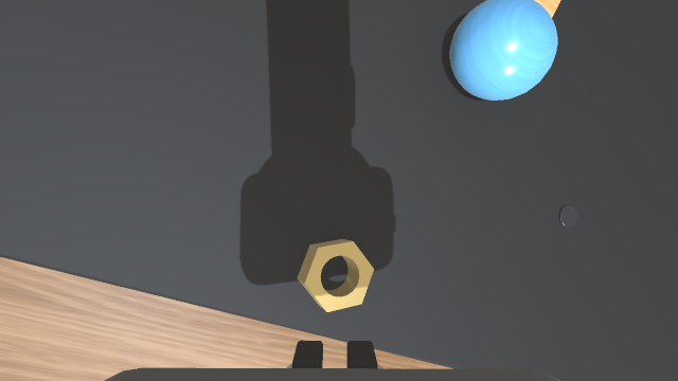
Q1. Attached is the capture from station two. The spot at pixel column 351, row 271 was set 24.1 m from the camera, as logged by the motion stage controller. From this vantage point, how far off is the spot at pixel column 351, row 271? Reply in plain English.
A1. Roughly 24.1 cm. The 24.1 m figure must have the wrong number or unit.

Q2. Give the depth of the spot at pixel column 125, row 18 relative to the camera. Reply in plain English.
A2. The spot at pixel column 125, row 18 sits about 21.3 cm away.

